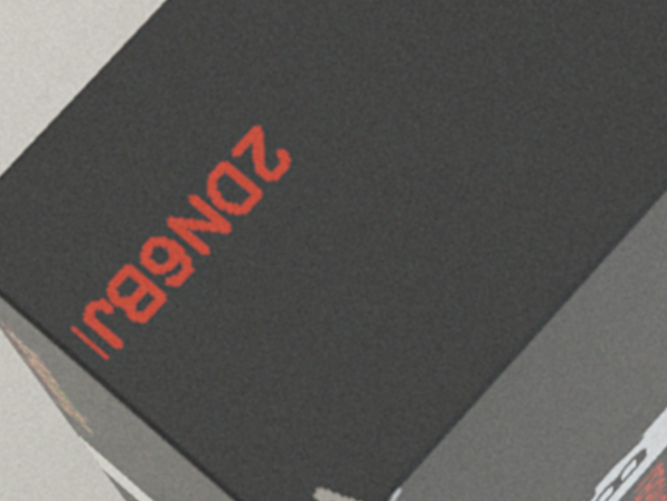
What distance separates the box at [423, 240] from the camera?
The distance from the camera to the box at [423, 240] is 46.7 centimeters.
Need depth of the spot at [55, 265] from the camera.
Relative to the camera, the spot at [55, 265] sits at a depth of 47.1 centimeters.
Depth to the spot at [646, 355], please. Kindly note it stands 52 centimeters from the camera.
In camera coordinates, the spot at [646, 355] has a depth of 52 centimeters.
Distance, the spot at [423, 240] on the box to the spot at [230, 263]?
A string stretched from the spot at [423, 240] on the box to the spot at [230, 263] would measure 2.4 centimeters.
